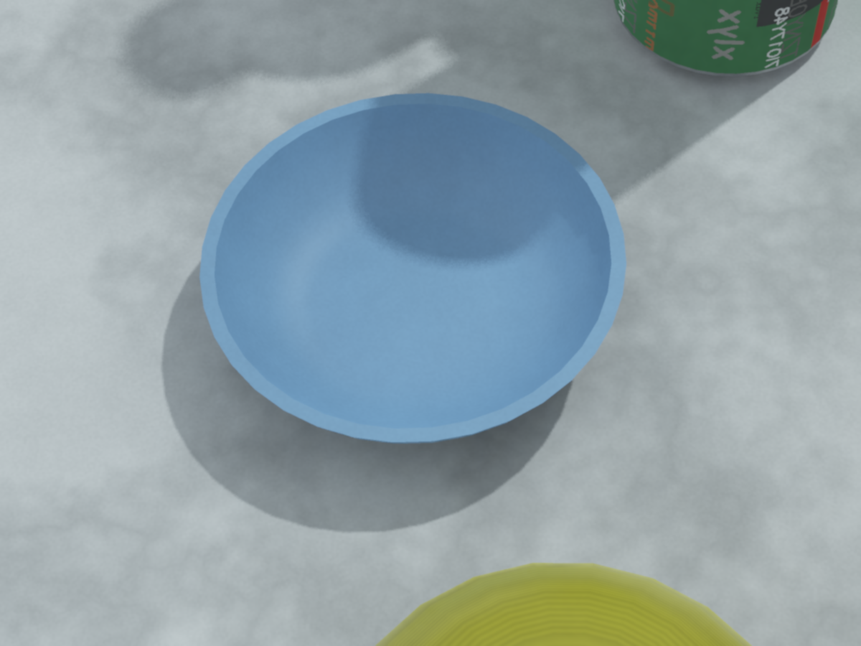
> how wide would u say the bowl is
Approx. 8.6cm.
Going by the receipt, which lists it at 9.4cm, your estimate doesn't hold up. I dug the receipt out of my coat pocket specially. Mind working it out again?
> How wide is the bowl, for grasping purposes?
9.4cm.
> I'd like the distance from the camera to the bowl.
Approx. 38.2cm.
